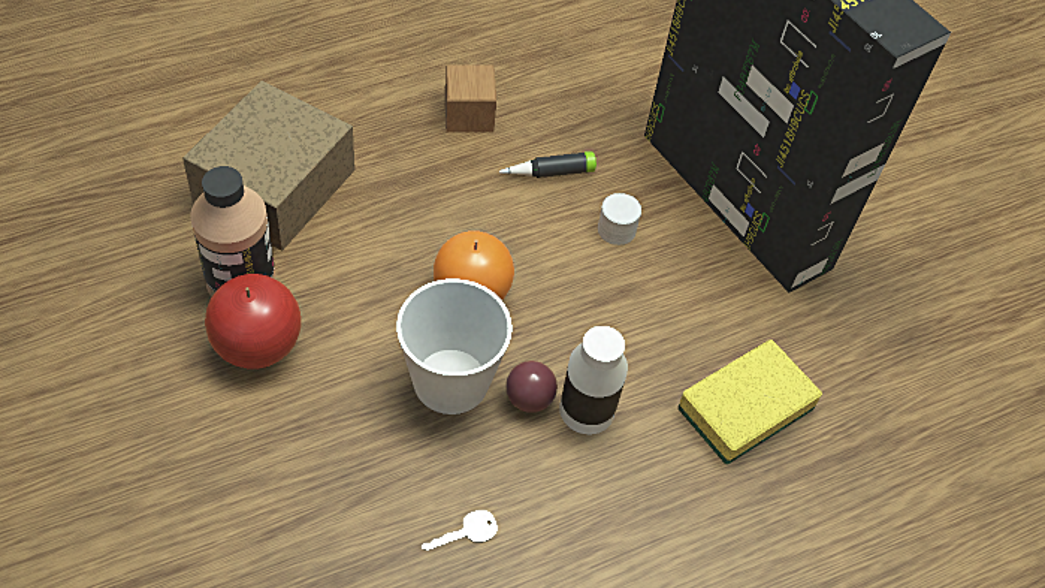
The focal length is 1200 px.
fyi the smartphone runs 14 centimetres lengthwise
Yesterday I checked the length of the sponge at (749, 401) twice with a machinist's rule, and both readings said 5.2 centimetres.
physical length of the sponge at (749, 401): 5.2 centimetres.
